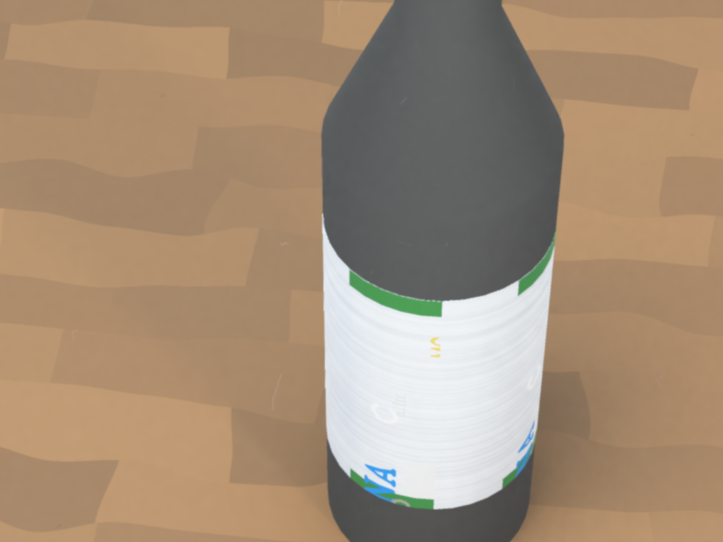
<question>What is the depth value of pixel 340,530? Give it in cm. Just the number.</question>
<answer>80.7</answer>
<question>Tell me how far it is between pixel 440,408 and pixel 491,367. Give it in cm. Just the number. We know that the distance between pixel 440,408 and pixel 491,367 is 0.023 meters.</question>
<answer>2.3</answer>
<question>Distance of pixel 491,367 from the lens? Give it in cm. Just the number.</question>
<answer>70.4</answer>
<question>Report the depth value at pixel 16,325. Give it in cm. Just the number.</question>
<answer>86.2</answer>
